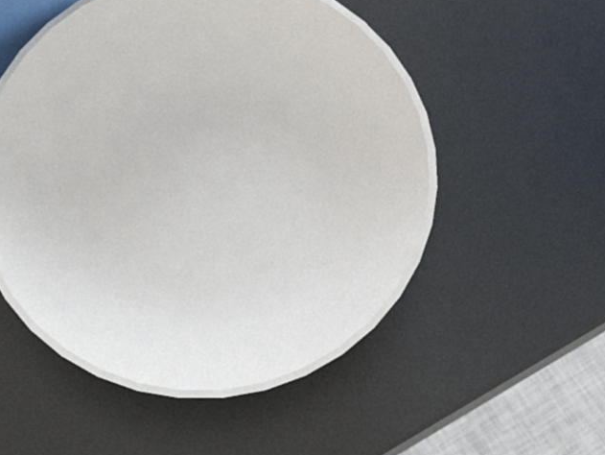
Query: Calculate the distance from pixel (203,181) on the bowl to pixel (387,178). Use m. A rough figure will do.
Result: 0.08 m
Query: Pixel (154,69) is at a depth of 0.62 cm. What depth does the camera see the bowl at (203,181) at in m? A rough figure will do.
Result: 0.61 m
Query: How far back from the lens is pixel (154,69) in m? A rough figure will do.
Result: That 0.62 cm doesn't fit this picture. I'd estimate 0.62 m.
